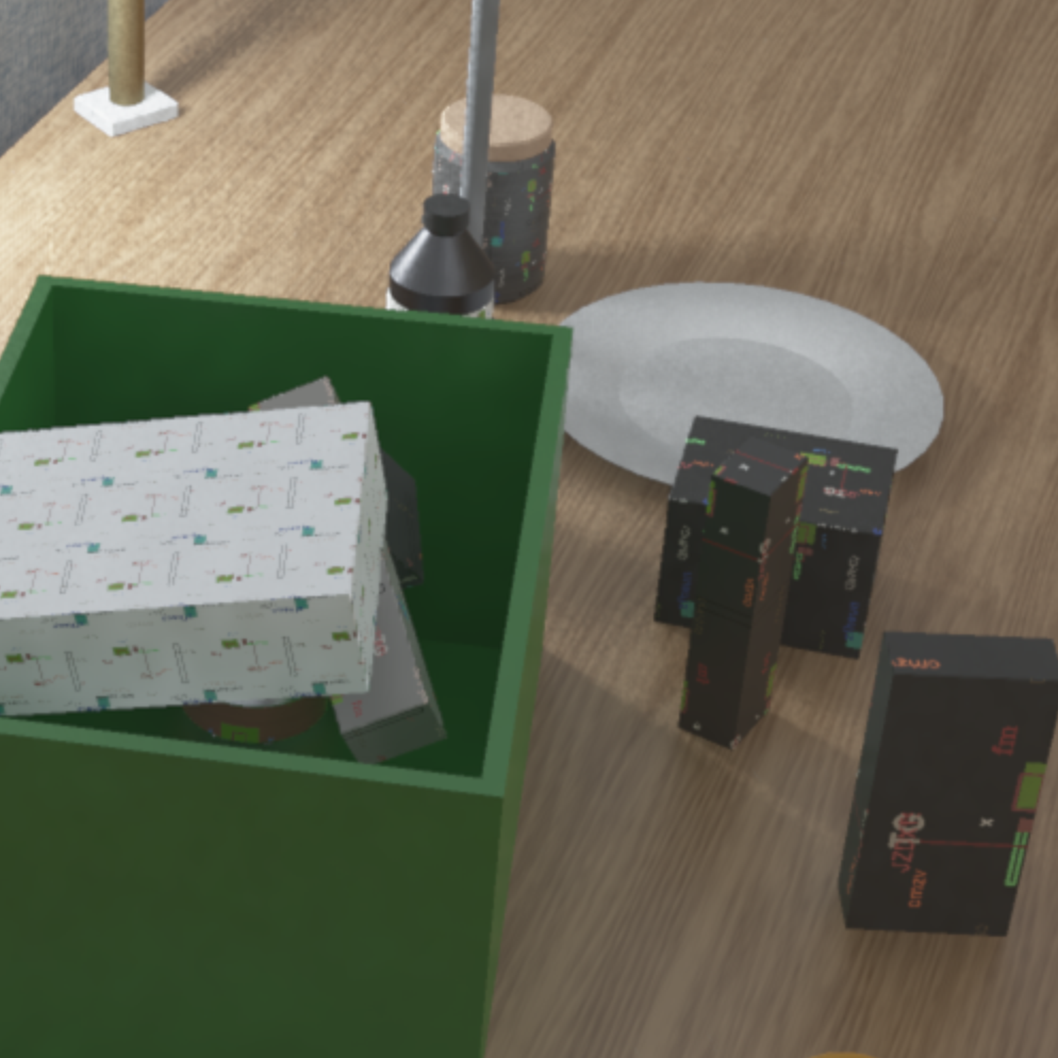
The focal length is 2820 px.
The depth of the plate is 1.9 m.
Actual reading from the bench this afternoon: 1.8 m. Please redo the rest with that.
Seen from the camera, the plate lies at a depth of 1.8 m.
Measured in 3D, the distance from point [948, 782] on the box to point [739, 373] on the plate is 0.5 m.
